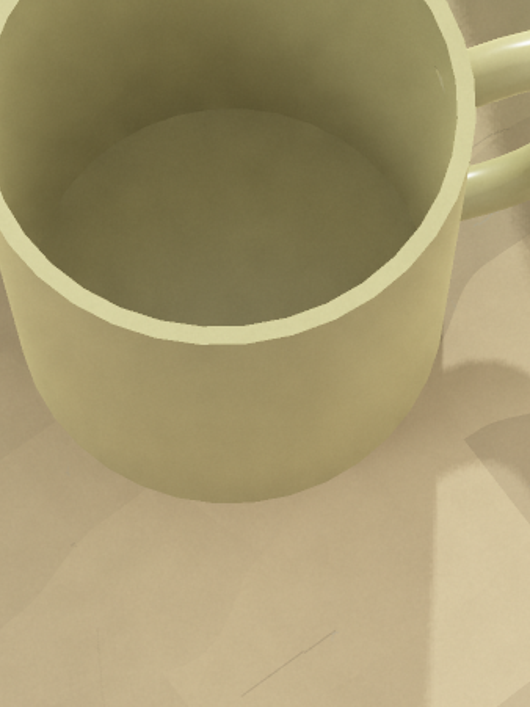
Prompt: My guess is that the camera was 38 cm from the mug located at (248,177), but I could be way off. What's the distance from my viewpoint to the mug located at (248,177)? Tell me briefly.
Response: Maybe 51.4 cm.

